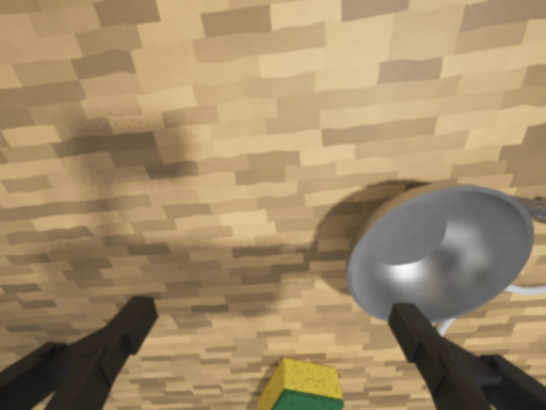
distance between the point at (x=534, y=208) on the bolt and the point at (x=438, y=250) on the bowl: 2.4 inches
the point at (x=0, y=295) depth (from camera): 8.2 inches
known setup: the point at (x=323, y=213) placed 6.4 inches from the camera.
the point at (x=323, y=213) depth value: 6.4 inches
